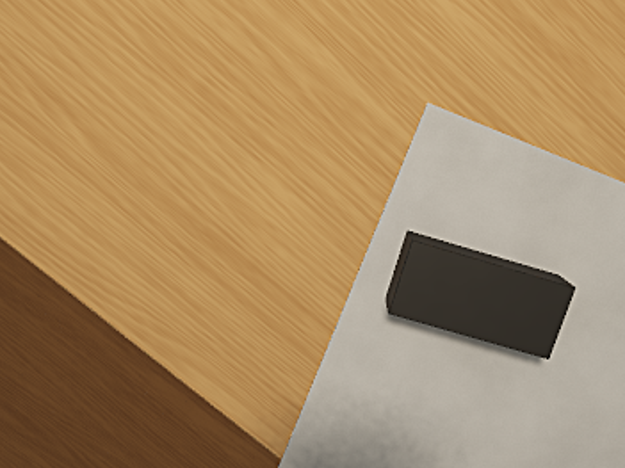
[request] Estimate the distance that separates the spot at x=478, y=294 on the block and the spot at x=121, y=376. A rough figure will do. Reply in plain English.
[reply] Taking depth into account, the spot at x=478, y=294 on the block and the spot at x=121, y=376 are 118 centimeters apart.
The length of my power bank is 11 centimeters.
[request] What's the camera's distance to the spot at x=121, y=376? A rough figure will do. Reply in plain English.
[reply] The distance between the lens and the spot at x=121, y=376 is 136 centimeters.
